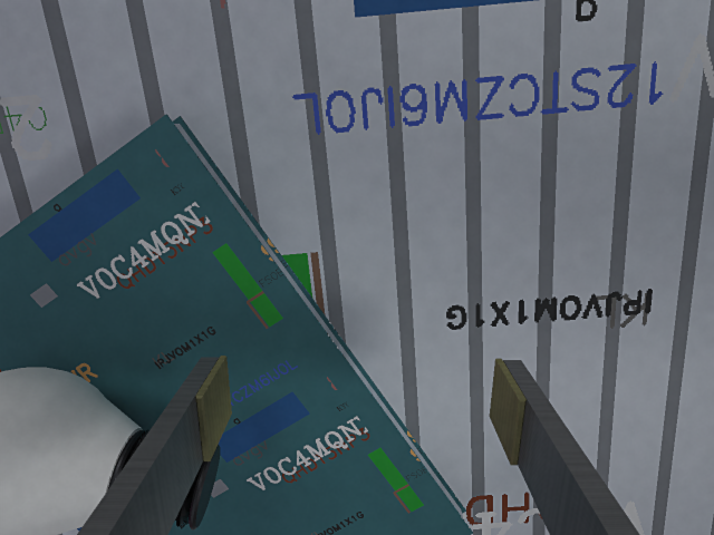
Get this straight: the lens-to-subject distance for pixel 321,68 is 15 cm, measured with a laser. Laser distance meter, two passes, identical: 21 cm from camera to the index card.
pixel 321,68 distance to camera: 15 cm
